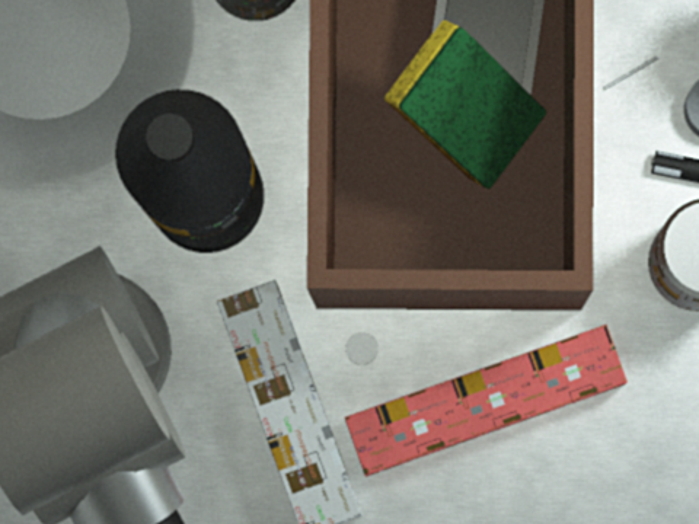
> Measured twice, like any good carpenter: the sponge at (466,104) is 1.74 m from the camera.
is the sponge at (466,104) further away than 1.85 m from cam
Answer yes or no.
No.
